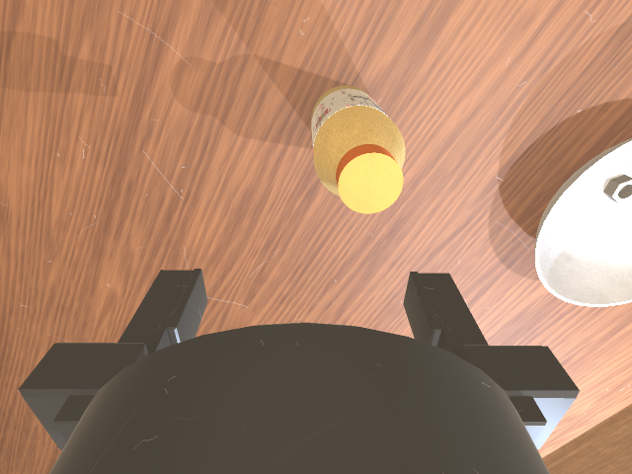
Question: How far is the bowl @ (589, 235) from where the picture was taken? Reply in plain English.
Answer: The bowl @ (589, 235) sits about 12.6 inches away.

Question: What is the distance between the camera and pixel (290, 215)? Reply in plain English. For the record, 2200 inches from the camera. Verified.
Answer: That 2200 inches doesn't fit this picture. I'd estimate 12 inches.

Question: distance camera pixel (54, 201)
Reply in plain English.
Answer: Approximately 11.5 inches.

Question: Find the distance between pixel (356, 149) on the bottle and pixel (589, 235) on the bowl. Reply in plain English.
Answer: That's roughly 11.2 inches.

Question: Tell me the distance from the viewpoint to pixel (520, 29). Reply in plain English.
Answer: That's 9.3 inches.

